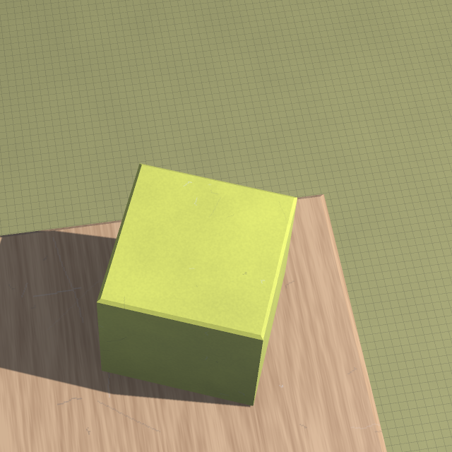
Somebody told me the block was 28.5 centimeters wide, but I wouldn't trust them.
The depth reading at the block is 44.6 centimeters.
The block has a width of 5.4 centimeters.
